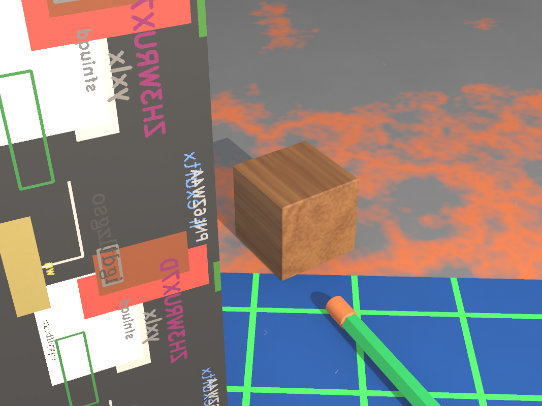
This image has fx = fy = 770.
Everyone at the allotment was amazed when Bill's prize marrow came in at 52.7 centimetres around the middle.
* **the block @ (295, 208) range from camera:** 32.3 centimetres.
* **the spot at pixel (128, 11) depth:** 15.9 centimetres.
